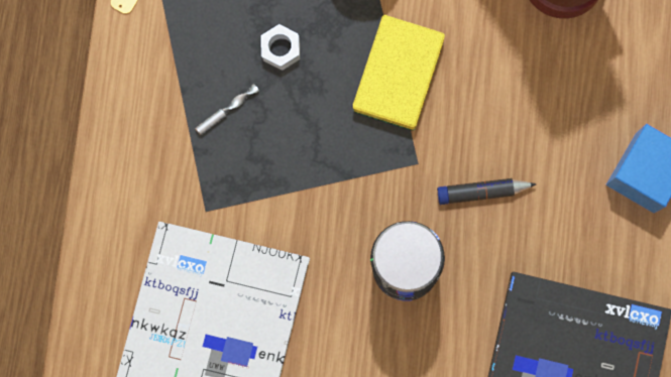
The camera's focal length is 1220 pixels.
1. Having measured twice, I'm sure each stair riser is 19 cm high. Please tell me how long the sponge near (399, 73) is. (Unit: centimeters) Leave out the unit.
10.8
